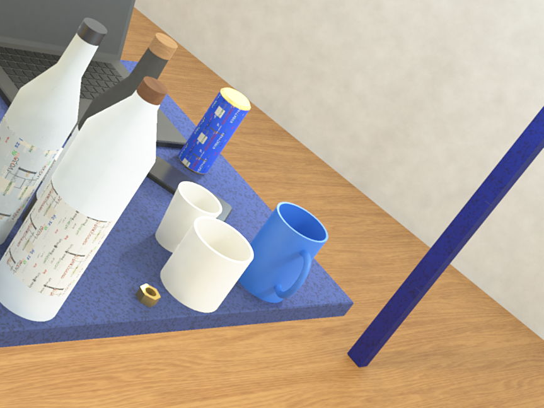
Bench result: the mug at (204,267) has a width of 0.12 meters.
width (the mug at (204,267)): 0.12 meters
